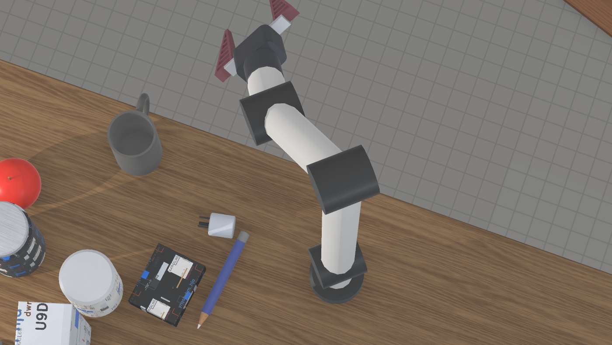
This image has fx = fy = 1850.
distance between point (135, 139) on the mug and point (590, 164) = 112 centimeters
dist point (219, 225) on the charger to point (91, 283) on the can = 20 centimeters
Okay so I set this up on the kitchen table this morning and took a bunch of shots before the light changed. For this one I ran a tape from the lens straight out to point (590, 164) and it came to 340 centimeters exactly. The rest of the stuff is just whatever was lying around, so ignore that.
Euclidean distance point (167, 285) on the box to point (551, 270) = 52 centimeters
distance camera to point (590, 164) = 340 centimeters
